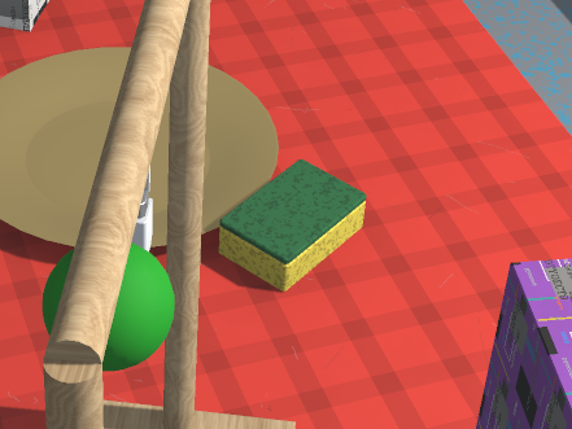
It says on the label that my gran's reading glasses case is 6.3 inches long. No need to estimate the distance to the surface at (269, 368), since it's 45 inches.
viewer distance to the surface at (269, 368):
45 inches.
